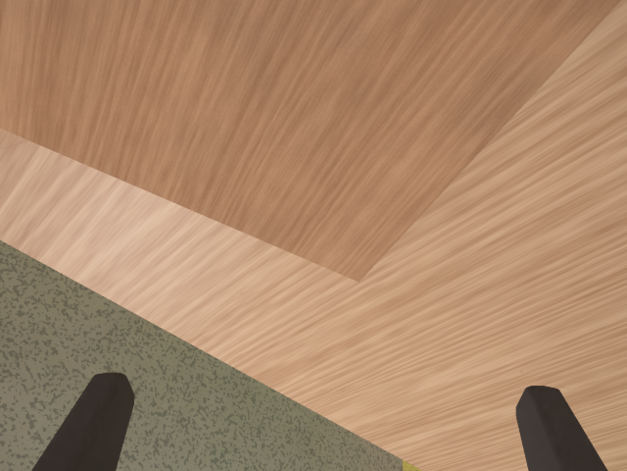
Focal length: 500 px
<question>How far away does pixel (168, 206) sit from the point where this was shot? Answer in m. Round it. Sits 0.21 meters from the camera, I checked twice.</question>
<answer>0.21</answer>
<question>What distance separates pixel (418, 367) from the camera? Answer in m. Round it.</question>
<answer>0.27</answer>
